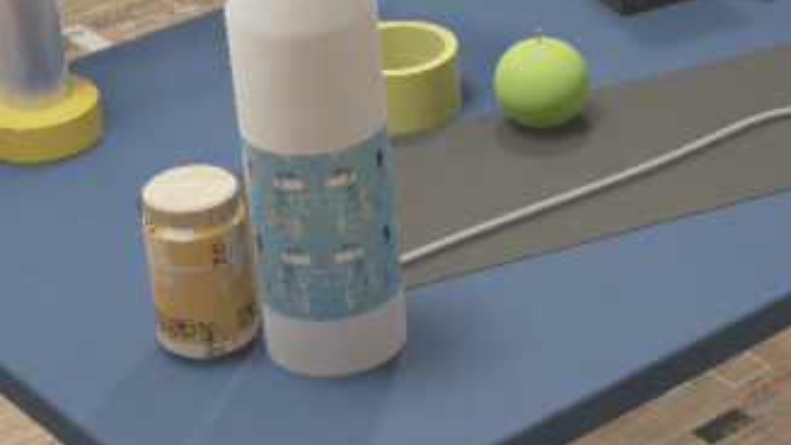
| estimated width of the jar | 6 centimetres |
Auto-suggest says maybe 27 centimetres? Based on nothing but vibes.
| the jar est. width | 6 centimetres |
